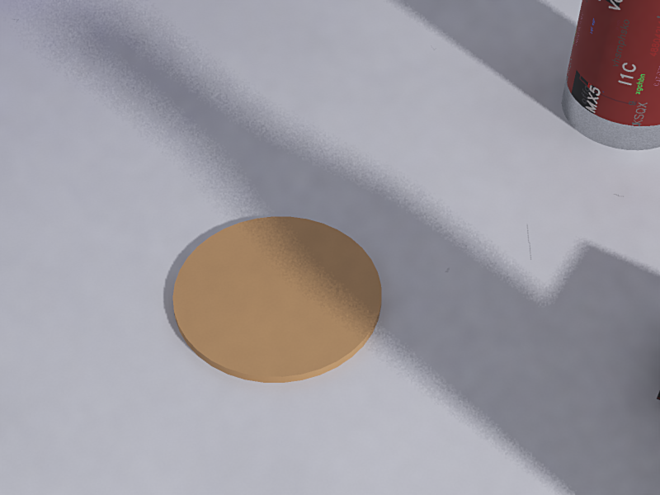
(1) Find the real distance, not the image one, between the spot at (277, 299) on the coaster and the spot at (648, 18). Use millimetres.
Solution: I get 195 mm.
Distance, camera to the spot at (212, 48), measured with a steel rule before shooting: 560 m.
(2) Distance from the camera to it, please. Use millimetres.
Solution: It looks closer to 559 mm, so I'd double-check that 560 m.
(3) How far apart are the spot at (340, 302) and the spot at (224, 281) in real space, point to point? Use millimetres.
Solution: Looks like 49 mm.
